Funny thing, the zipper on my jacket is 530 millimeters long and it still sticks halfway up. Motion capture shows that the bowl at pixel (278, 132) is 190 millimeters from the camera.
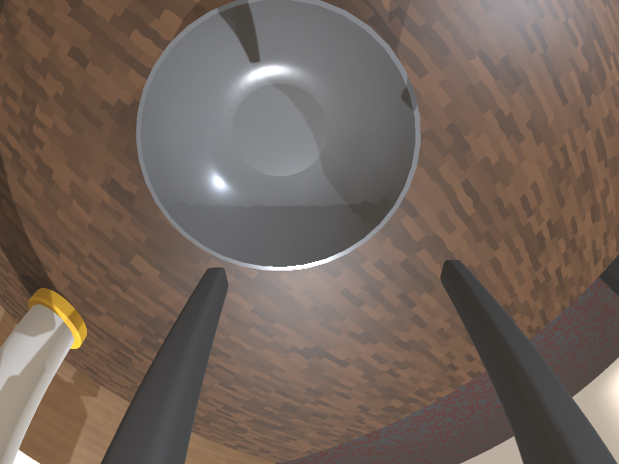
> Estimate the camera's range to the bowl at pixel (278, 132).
190 millimeters
